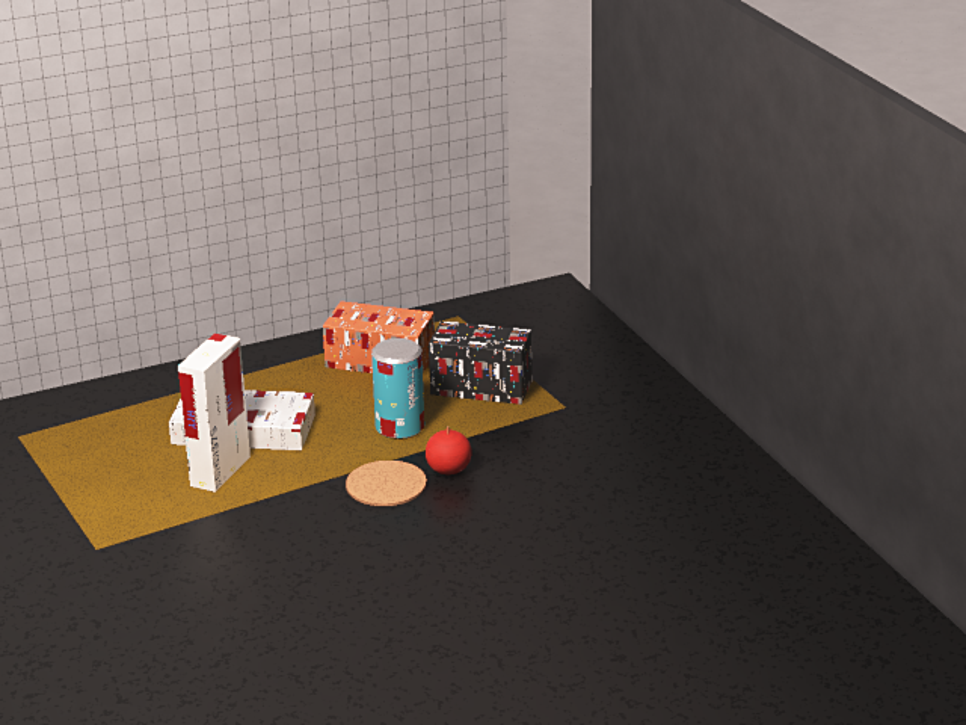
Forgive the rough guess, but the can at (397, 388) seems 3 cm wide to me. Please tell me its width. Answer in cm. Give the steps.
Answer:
Depth ≈ 271.6 cm
Opposite edges: (373, 389), (421, 388)
Span in pixels = sqrt((421 - 373)^2 + (389 - 388)^2) = 48 px
Focal length ≈ 2060 px
Real span = depth * span in pixels / focal length = 271.6 * 48 / 2060 = 6.3 cm
